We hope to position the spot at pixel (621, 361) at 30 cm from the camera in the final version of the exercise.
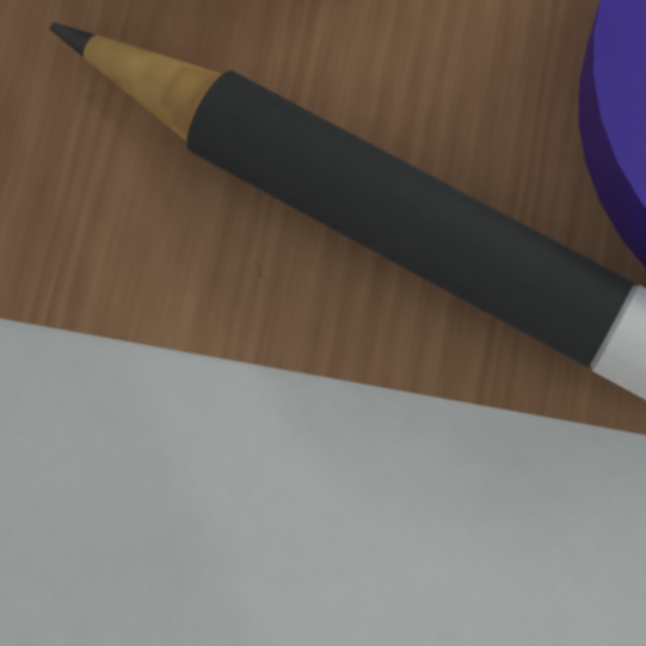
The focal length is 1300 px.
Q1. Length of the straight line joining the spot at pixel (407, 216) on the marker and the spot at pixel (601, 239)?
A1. 4 cm

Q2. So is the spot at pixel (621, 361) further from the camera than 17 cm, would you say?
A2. yes

